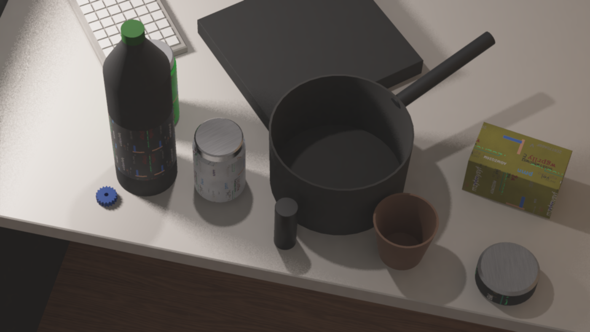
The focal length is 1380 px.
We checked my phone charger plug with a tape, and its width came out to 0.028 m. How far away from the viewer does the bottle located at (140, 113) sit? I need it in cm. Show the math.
Actual size ≈ 8.6 cm
Opposite edges: (108, 111), (172, 103)
Apparent size = √((172 - 108)² + (111 - 103)²) = 64 px
Distance from the camera = focal length × actual size / apparent size = 1380 × 8.6 / 64 = 185.4 cm
